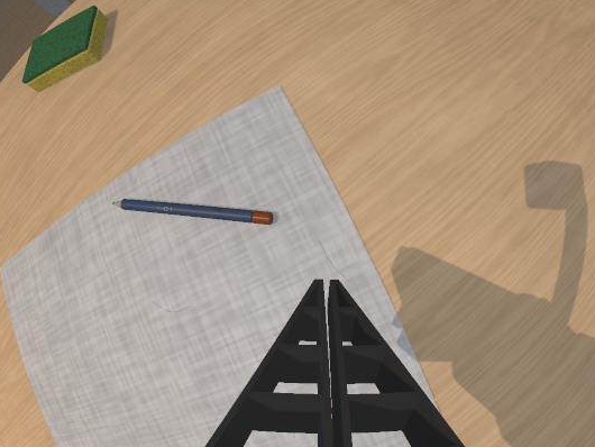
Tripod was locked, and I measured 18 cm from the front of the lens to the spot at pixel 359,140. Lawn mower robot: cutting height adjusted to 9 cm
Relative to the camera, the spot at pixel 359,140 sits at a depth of 18 cm.
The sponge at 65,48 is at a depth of 20 cm.
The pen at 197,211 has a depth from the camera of 18 cm.
